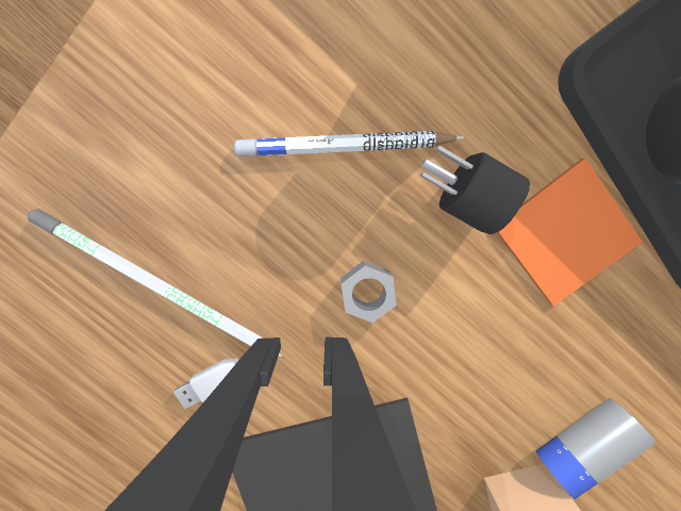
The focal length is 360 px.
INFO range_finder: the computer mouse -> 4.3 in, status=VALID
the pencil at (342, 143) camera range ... 6.8 in
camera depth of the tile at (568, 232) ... 7.2 in
